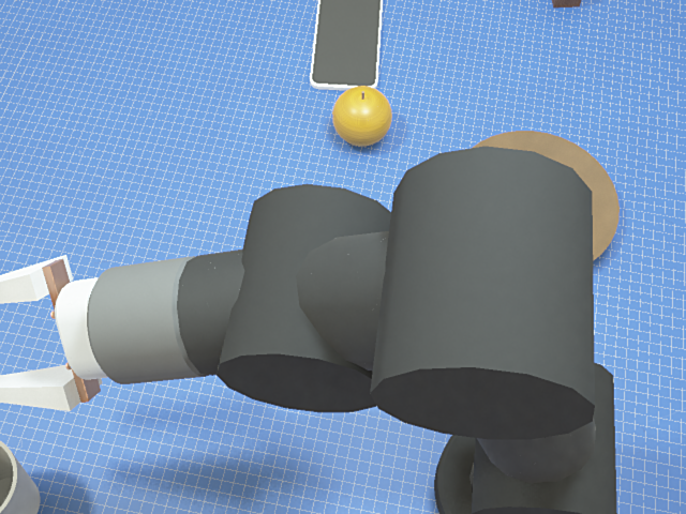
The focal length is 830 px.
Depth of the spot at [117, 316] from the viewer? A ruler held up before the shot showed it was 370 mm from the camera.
370 mm

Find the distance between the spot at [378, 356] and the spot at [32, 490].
340 mm

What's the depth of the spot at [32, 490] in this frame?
521 mm

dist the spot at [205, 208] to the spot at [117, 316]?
283 mm

